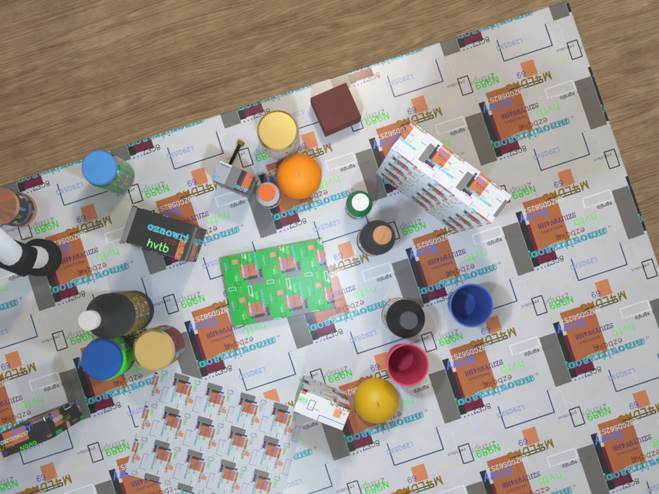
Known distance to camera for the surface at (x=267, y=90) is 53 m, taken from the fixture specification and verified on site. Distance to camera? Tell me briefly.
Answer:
Roughly 2.15 m. The 53 m figure must have the wrong number or unit.
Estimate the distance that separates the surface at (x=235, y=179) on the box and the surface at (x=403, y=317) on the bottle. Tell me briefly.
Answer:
Around 0.38 m, point to point.
